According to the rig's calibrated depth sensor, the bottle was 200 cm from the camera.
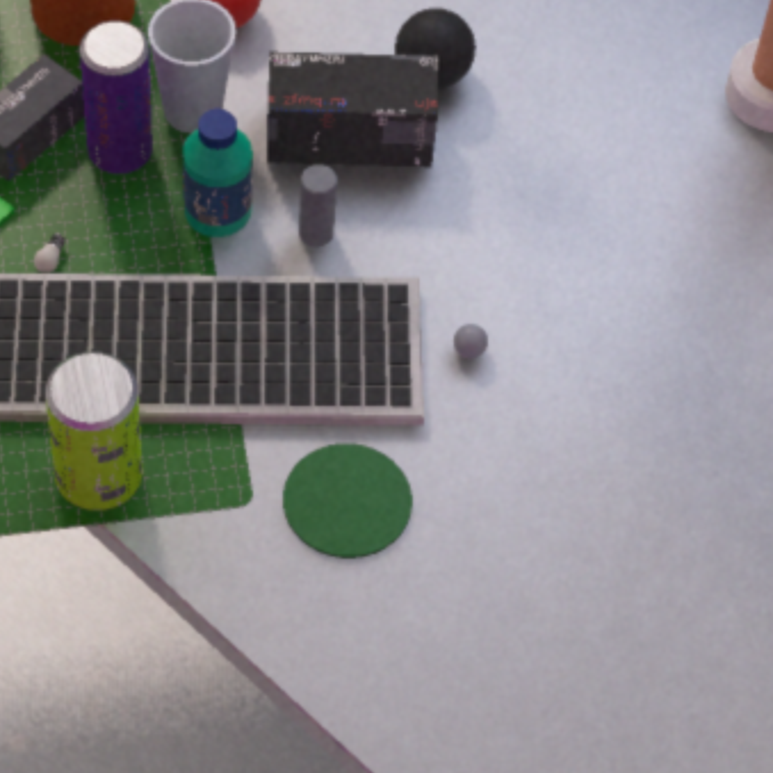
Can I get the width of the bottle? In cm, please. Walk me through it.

Distance = 200.0 cm, as given
Edge pixels: (183, 173), (251, 173)
Size in pixels = 251 − 183 = 68 px
Focal length ≈ 2550 px
True size = distance × size in pixels ÷ focal length = 200.0 × 68 ÷ 2550 = 5.3 cm
